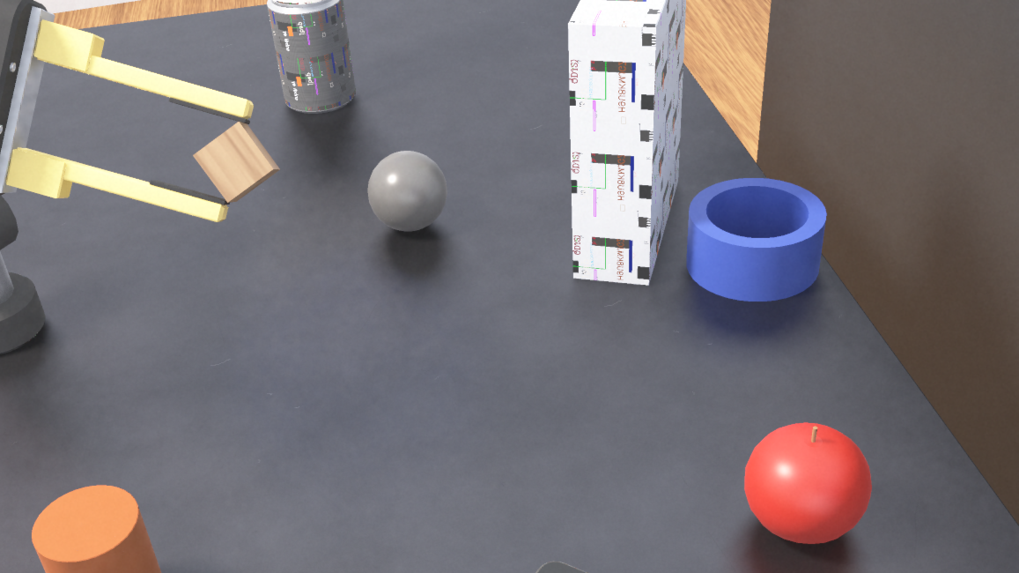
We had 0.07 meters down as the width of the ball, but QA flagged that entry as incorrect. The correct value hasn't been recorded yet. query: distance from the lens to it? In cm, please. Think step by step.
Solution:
Actual size ≈ 6.4 cm
Edge pixels: (369, 178), (444, 203)
Apparent size = √((444 − 369)² + (203 − 178)²) = 79 px
Focal length ≈ 1180 px
Depth = focal length × actual size / apparent size = 1180 × 6.4 / 79 = 95.6 cm
